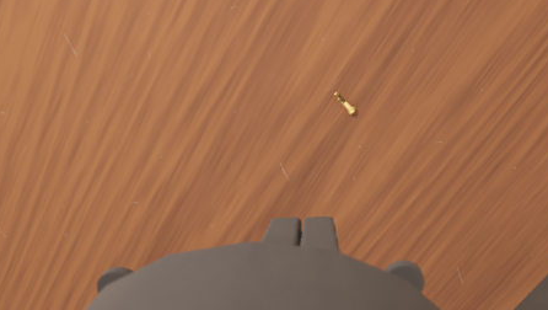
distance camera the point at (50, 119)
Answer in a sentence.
The distance from the camera to the point at (50, 119) is 45 centimeters.
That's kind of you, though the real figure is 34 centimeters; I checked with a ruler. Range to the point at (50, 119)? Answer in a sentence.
The camera is separated from the point at (50, 119) by 34 centimeters.
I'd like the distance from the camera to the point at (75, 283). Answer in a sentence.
The distance from the camera to the point at (75, 283) is 38 centimeters.
